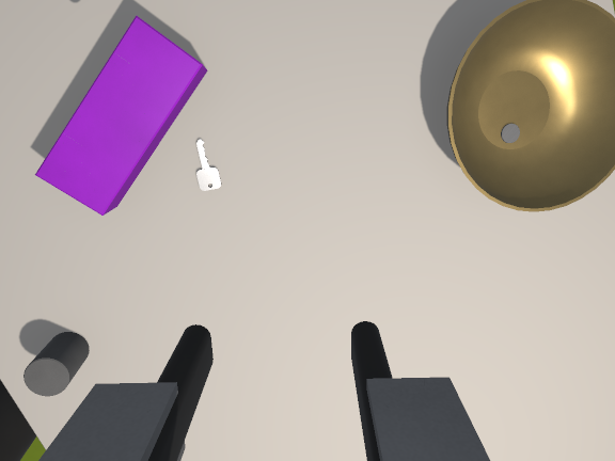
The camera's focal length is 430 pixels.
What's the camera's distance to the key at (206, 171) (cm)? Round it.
Approximately 38 centimeters.
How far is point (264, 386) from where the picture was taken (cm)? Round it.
Approximately 45 centimeters.
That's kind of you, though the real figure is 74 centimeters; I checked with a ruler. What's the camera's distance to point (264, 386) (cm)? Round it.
74 centimeters.
